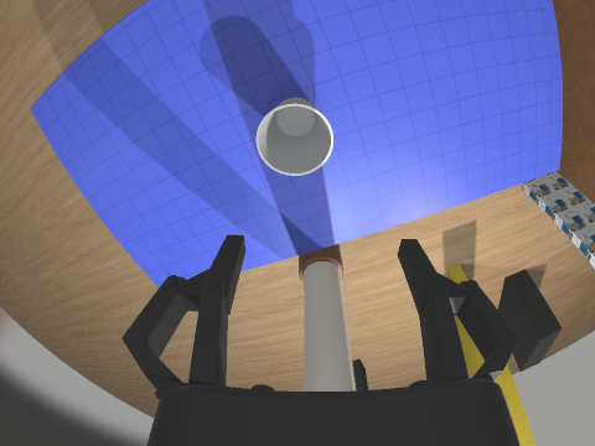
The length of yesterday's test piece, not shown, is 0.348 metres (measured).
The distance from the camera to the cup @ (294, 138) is 0.419 metres.
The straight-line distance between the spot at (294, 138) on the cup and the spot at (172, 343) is 2.434 metres.
